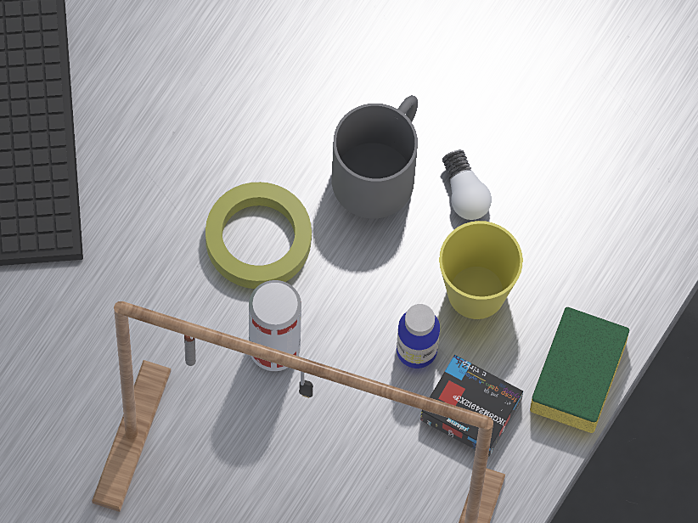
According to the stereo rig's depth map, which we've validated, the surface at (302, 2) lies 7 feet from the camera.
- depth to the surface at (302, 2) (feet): 7
